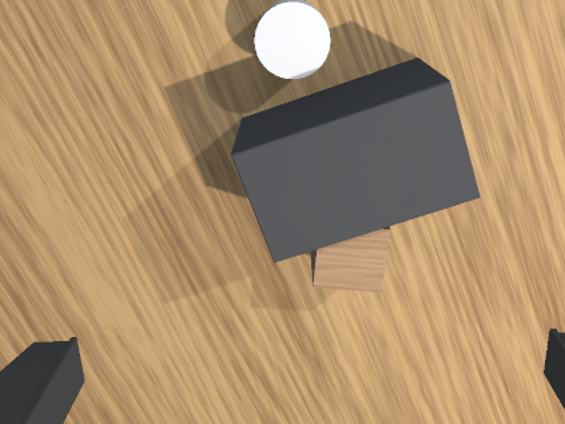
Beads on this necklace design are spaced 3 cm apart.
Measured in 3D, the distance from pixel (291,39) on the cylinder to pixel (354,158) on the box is 8 cm.
